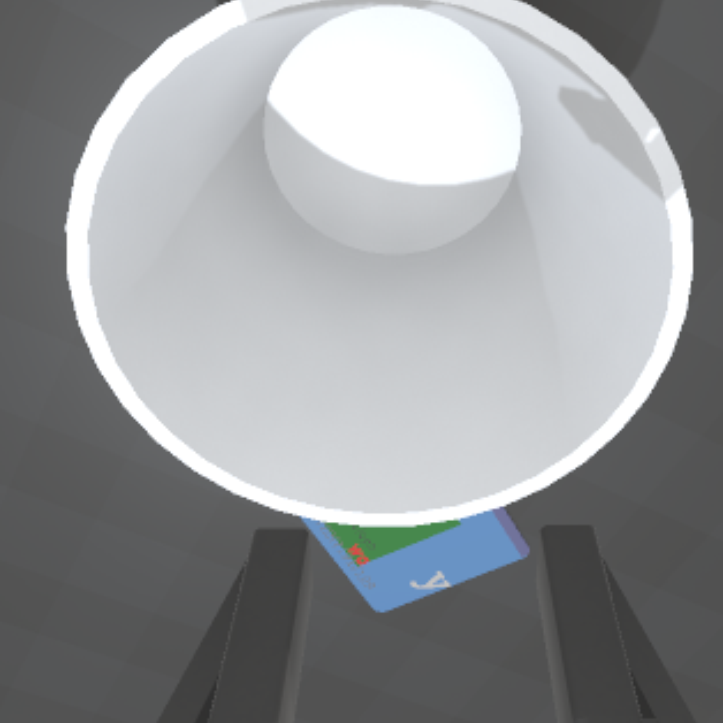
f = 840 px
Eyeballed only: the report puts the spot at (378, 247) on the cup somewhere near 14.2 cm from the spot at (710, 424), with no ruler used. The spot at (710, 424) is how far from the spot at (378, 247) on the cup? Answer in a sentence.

I get 10.8 cm.

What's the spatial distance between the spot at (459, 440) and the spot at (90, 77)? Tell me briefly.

Estimated: 11.4 cm.

